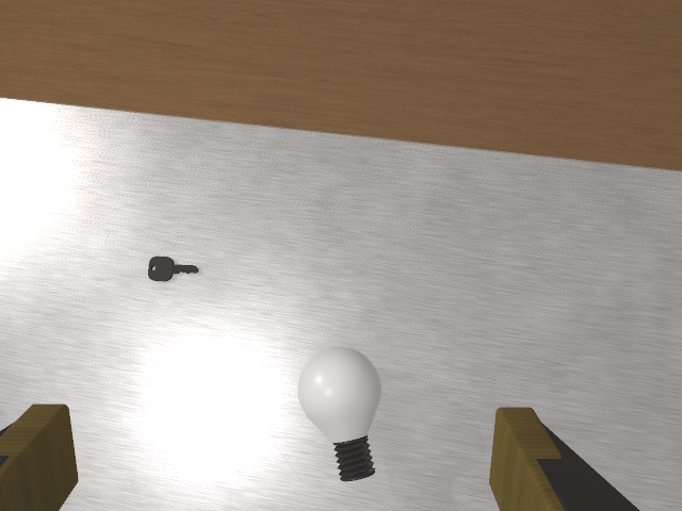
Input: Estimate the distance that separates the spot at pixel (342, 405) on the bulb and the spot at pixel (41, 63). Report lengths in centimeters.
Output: 160.9
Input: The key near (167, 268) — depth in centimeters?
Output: 45.4
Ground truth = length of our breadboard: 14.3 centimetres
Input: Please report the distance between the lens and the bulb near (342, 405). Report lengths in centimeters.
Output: 37
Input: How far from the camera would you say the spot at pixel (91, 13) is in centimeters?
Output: 159.5
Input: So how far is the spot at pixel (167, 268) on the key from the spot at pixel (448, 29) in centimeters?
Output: 127.8
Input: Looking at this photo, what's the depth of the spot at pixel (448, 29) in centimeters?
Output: 149.2
